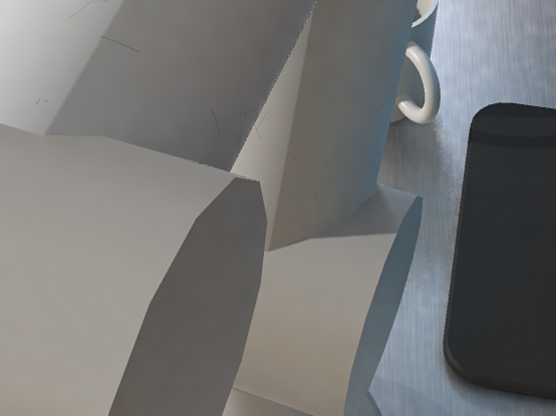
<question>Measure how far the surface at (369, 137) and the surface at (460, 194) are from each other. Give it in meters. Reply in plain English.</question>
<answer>It's about 0.348 metres.</answer>
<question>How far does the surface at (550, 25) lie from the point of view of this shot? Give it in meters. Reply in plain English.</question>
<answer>Its depth is about 0.9 metres.</answer>
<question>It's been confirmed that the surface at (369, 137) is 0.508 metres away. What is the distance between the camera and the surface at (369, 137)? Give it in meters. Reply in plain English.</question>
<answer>0.508 metres, going by the figure you gave.</answer>
